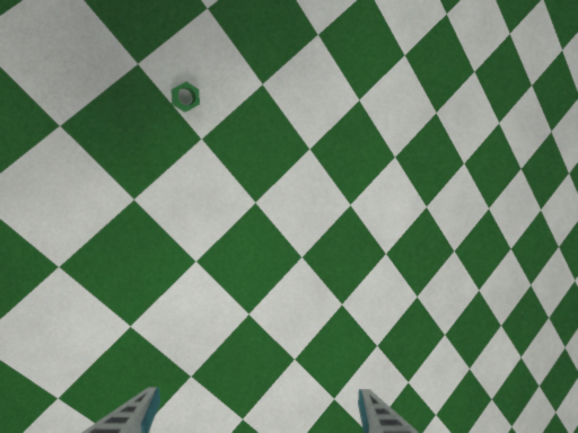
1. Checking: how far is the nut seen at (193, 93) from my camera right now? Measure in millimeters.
222
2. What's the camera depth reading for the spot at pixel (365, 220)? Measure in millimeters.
289
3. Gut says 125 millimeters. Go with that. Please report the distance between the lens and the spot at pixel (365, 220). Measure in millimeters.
289
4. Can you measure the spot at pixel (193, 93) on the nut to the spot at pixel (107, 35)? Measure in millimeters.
46
